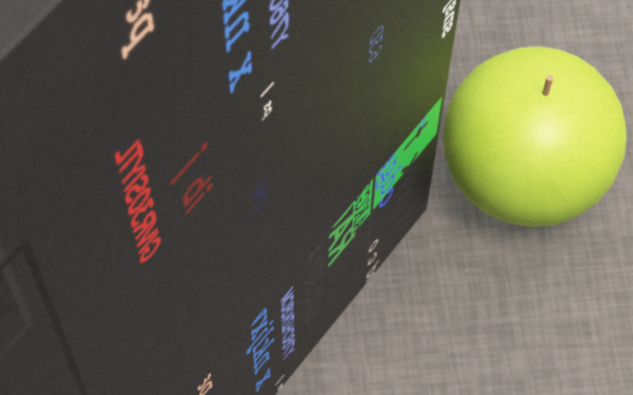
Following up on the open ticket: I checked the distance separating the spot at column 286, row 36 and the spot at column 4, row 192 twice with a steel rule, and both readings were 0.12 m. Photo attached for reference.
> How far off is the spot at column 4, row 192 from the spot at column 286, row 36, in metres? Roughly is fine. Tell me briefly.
0.12 m
